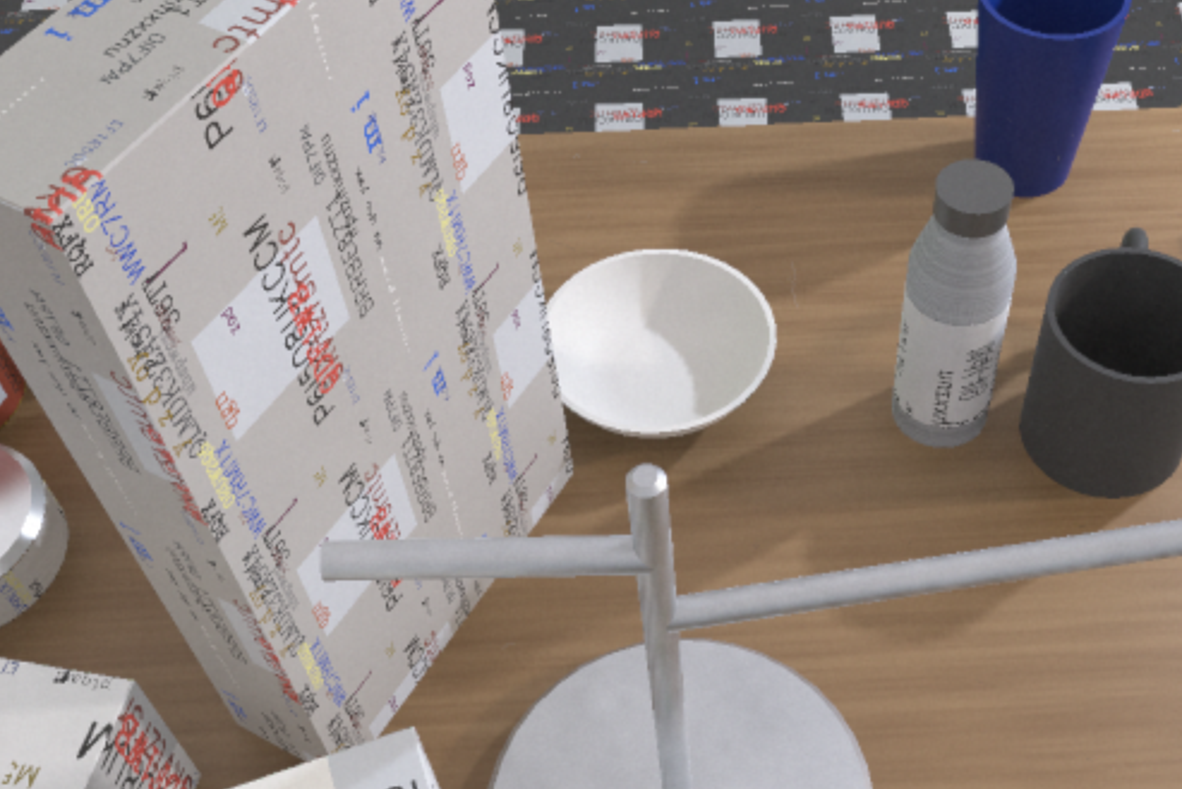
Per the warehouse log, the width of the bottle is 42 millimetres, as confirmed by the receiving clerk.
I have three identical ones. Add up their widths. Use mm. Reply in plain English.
That would be 126 millimetres.
